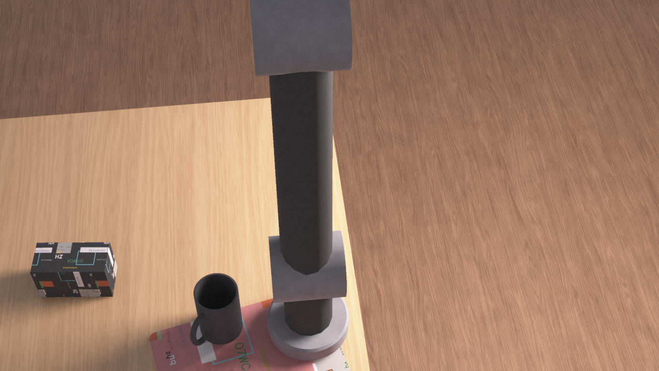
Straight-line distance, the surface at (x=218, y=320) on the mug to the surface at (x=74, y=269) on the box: 27 cm.
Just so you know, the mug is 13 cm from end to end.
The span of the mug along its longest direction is 13 cm.
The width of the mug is 8 cm.
